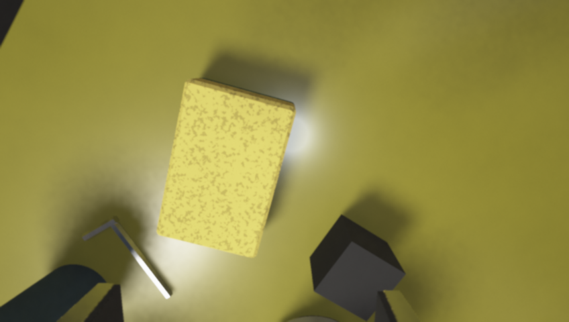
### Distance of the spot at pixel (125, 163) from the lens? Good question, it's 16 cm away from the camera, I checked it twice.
16 cm

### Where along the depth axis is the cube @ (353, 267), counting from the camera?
14.3 cm

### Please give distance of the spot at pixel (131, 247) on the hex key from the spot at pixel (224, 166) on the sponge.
7 cm

